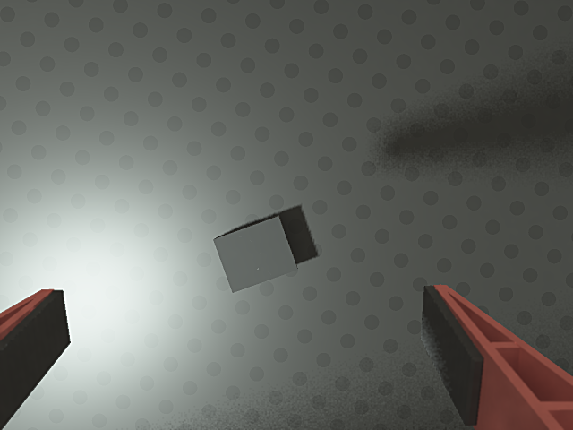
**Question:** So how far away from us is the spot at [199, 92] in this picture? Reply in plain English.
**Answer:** Around 283 mm.

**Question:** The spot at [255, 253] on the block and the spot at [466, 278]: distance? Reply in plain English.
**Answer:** About 123 mm apart.

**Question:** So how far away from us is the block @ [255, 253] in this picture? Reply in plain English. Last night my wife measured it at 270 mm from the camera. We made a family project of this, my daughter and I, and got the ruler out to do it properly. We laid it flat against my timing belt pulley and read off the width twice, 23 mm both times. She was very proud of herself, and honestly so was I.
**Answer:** It's 270 mm.

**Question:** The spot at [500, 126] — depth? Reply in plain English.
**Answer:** It's 289 mm away.

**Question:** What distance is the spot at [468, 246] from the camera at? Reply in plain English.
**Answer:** Depth: 292 mm.

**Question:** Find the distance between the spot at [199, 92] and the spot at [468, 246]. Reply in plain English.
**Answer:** 179 mm

